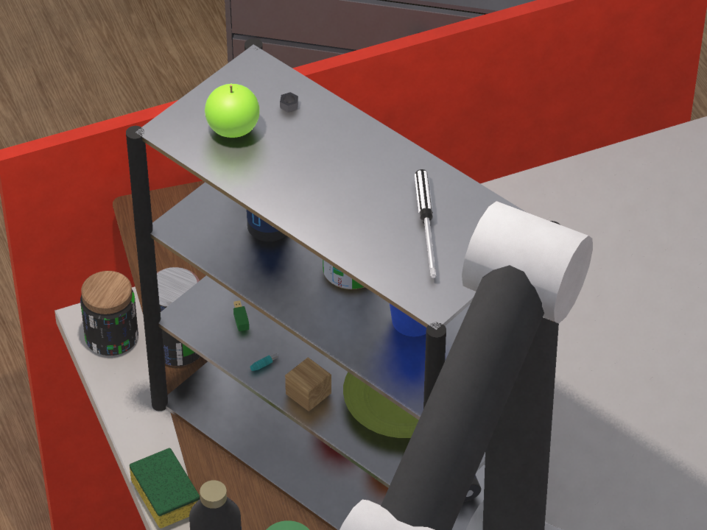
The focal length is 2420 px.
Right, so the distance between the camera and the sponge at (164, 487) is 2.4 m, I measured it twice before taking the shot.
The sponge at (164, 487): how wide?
0.05 m.
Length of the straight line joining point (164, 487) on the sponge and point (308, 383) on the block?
0.2 m.
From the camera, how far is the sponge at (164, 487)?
2.4 m.
